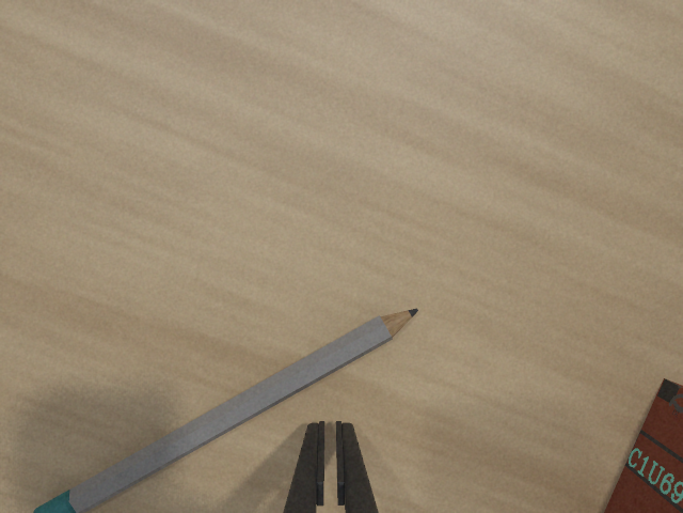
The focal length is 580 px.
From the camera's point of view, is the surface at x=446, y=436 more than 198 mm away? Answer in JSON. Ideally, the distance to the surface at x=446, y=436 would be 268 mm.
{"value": false}
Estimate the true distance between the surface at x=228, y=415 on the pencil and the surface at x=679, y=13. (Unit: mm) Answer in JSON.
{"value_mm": 164}
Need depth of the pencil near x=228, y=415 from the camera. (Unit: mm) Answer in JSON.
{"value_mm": 155}
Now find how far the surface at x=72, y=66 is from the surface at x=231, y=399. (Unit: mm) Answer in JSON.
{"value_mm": 96}
